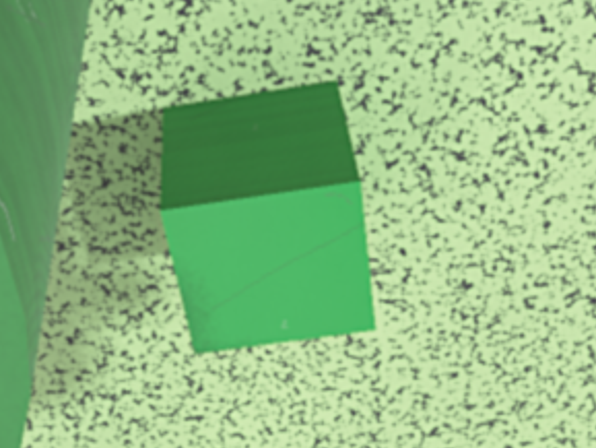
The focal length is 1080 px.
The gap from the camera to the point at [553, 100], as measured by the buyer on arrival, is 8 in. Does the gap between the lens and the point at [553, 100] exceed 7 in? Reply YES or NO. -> YES
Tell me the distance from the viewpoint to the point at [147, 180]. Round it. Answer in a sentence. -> The camera is 8 in from the point at [147, 180].
